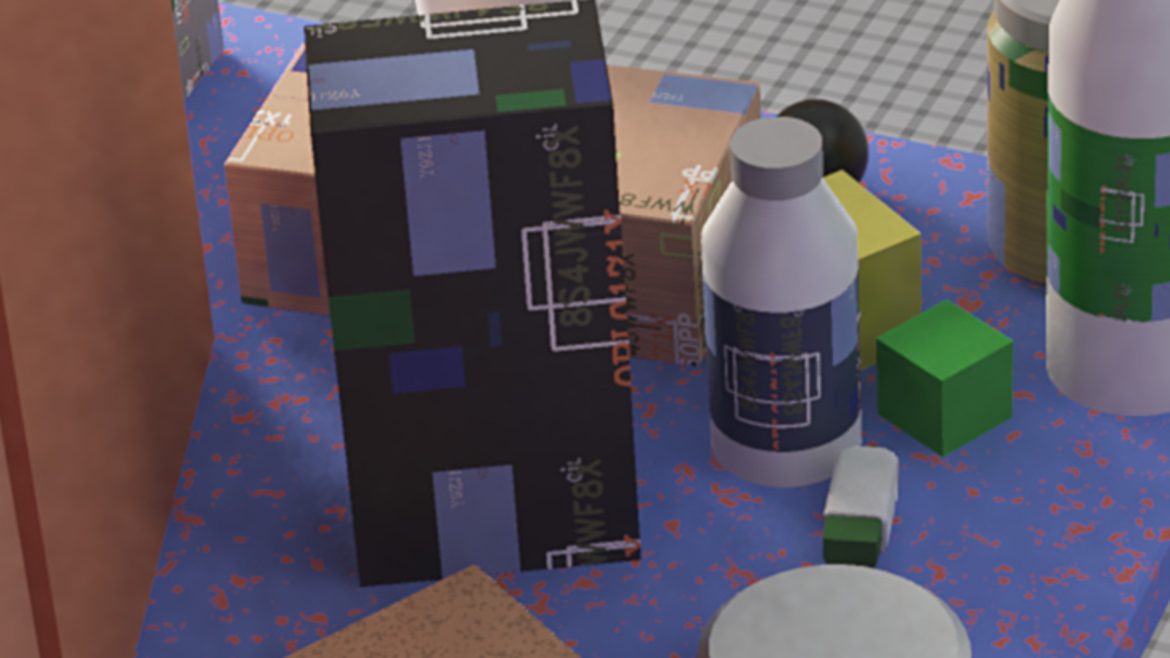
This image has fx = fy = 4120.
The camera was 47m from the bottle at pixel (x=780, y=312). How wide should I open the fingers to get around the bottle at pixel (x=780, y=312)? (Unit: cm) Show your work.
47m can't be right, so I'll go by the picture.
Depth ≈ 136.9 cm
Edge pixels: (705, 305), (858, 299)
Span in the image = √((858 - 705)² + (305 - 299)²) = 153 px
Real span = depth × span in the image / focal length = 136.9 × 153 / 4120 = 5.1 cm
